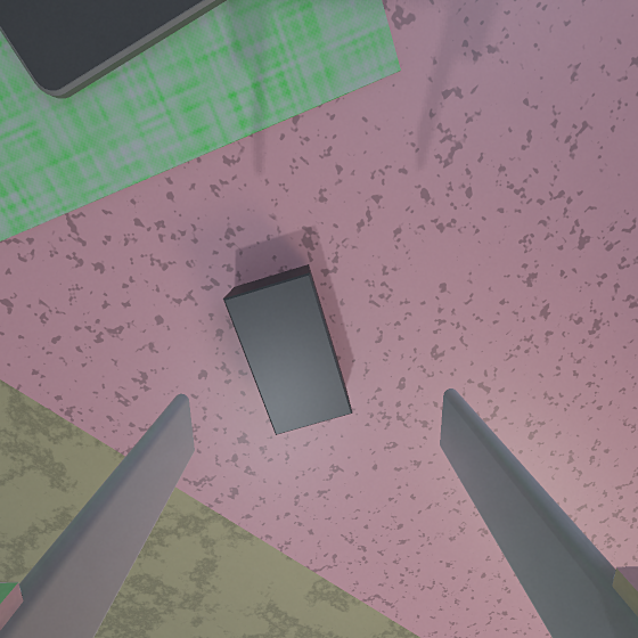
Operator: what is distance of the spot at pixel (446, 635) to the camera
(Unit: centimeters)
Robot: 32.8 cm
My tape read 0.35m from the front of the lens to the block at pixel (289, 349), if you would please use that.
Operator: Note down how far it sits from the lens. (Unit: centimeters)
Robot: 35 cm
